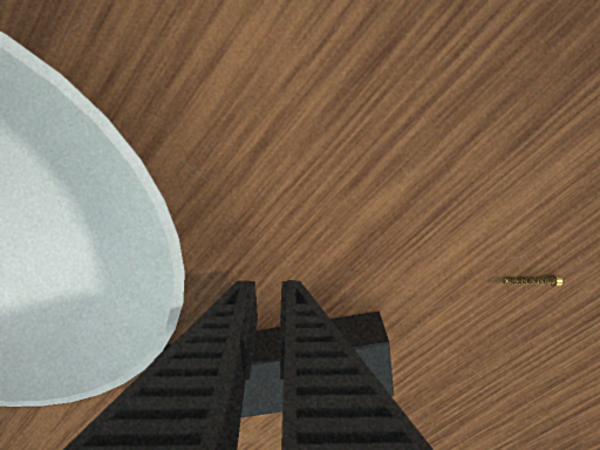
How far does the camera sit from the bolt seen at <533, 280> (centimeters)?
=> 14 centimeters.
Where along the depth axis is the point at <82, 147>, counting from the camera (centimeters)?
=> 10 centimeters.
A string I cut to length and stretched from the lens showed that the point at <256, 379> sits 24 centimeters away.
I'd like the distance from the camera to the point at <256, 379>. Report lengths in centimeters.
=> 24 centimeters.
